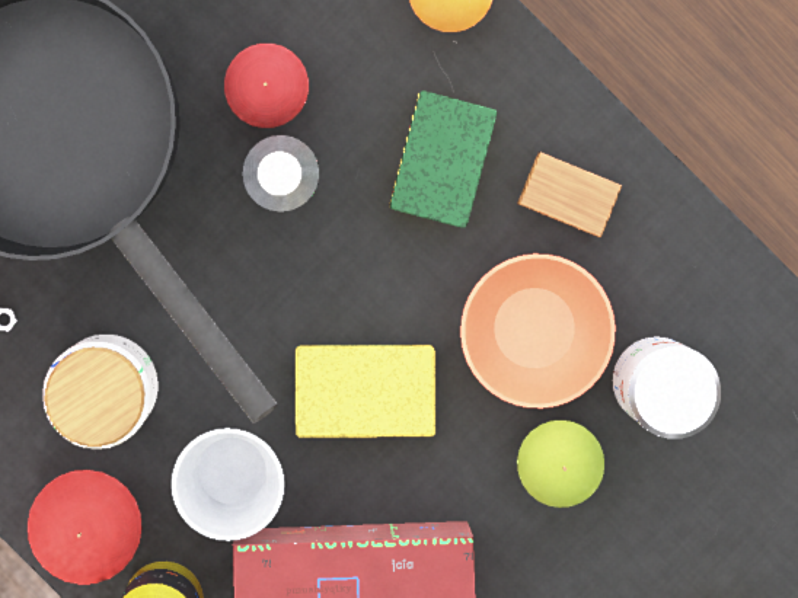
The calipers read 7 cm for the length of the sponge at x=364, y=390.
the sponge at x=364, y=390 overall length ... 7 cm
